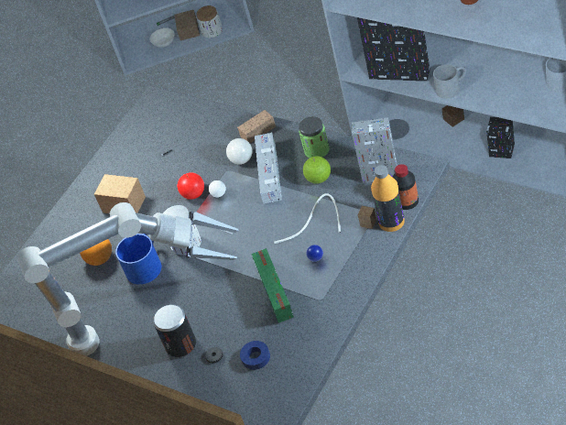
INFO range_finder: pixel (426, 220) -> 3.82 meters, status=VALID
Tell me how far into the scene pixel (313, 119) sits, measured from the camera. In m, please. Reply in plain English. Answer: 2.9 meters.
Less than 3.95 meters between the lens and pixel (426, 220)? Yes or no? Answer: Yes
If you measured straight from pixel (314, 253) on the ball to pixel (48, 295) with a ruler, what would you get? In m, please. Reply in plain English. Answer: I get 0.58 meters.
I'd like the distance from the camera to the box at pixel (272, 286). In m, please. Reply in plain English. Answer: That's 2.66 meters.
